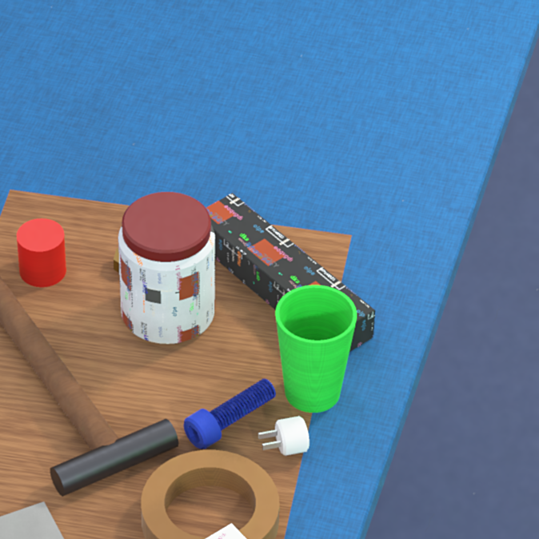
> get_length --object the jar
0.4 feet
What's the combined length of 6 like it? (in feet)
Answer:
2.4
